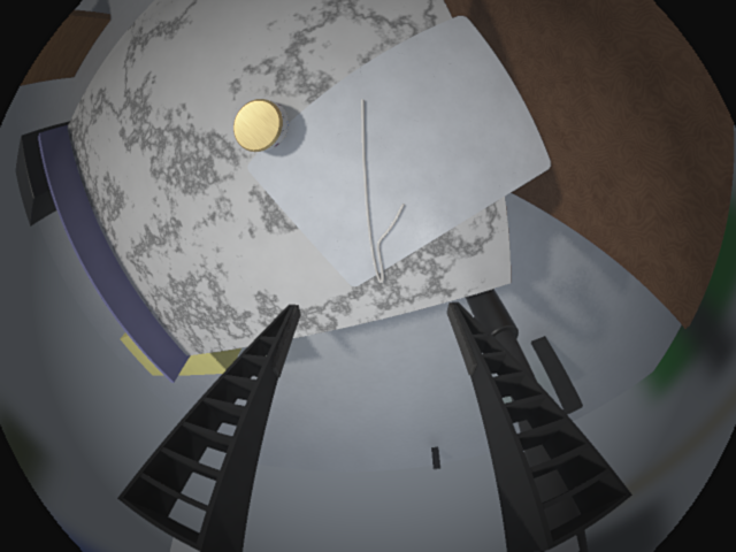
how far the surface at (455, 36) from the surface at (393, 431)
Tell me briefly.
~302.9 centimetres
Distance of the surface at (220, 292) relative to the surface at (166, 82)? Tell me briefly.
Estimated: 48.3 centimetres.
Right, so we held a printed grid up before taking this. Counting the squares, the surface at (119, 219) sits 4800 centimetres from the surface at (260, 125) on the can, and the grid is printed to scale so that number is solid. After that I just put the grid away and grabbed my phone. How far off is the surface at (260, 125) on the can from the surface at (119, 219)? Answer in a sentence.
Roughly 51.5 centimetres. The 4800 centimetres figure must have the wrong number or unit.
